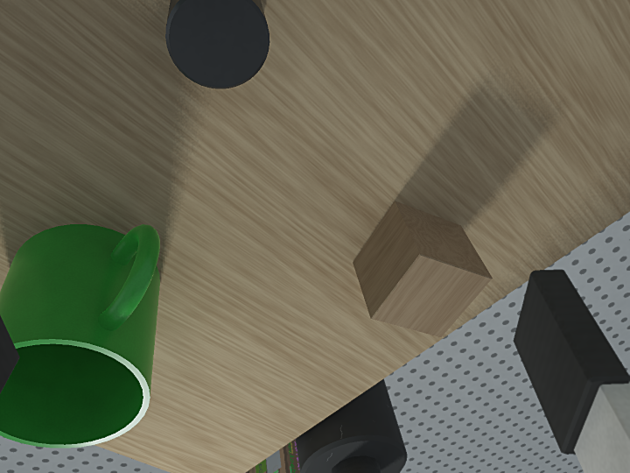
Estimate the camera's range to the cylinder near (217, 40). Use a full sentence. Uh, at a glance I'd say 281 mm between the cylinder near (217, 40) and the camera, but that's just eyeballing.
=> The camera is separated from the cylinder near (217, 40) by 216 mm.
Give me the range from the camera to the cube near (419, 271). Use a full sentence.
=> Along the camera's viewing axis, the cube near (419, 271) is 293 mm out.
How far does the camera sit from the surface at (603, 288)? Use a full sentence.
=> Along the camera's viewing axis, the surface at (603, 288) is 1804 mm out.
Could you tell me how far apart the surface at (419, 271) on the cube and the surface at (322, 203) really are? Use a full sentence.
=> As the crow flies, the surface at (419, 271) on the cube to the surface at (322, 203) is 67 mm.
